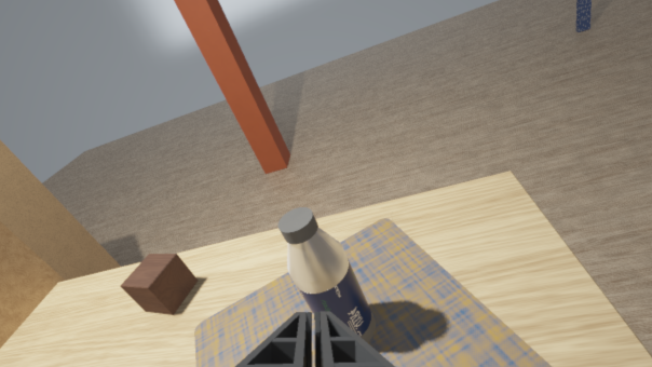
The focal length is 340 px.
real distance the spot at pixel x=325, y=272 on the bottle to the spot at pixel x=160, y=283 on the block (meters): 0.279
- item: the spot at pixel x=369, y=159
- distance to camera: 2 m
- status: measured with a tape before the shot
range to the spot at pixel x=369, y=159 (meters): 2
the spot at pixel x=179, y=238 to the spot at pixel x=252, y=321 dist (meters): 1.816
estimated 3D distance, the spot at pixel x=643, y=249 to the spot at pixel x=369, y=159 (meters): 1.235
